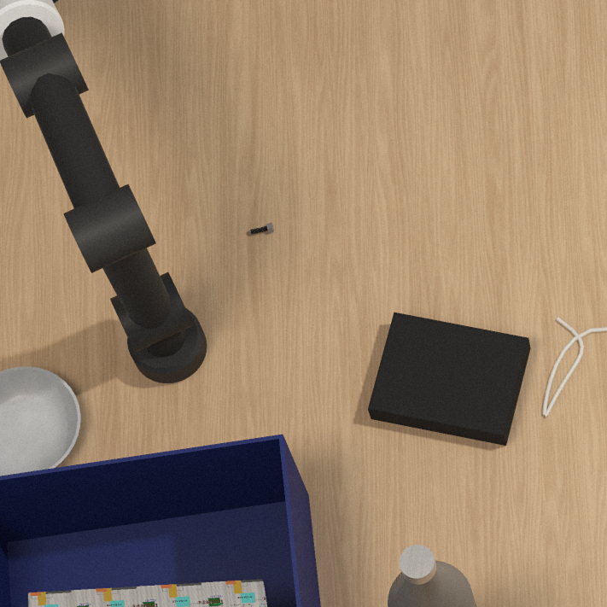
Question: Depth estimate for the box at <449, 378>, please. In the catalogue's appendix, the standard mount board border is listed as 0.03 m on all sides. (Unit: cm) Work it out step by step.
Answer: Real span ~ 13.9 cm
Edges: (380, 364), (519, 392)
Apparent span = sqrt((519 - 380)**2 + (392 - 364)**2) = 142 px
Focal length ~ 2840 px
Distance = focal length * real span / apparent span = 2840 * 13.9 / 142 = 278.0 cm
